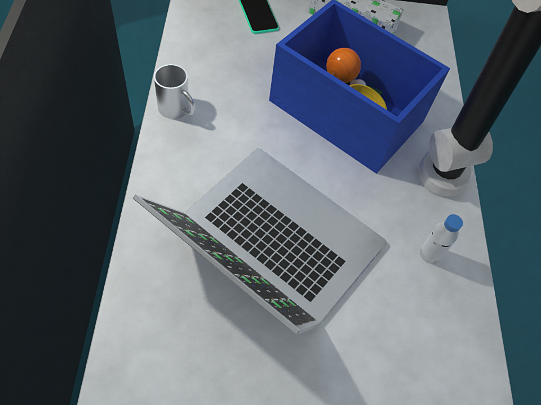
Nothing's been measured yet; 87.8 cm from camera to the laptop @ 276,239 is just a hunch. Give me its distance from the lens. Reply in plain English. That's 108 cm.
